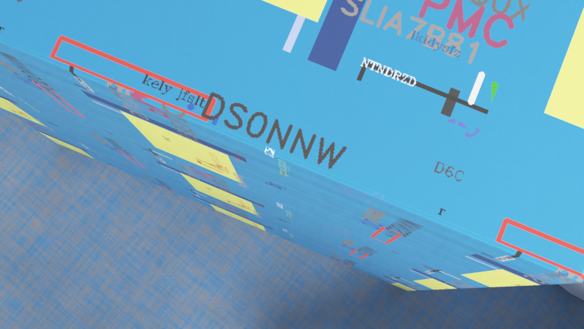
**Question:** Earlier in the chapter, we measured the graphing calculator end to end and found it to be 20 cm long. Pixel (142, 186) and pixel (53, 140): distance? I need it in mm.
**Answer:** about 43 millimeters

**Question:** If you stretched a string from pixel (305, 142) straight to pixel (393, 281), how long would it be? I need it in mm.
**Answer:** about 193 millimeters

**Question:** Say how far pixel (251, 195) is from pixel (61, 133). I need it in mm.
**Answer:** about 102 millimeters

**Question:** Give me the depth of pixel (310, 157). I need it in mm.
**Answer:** about 133 millimeters

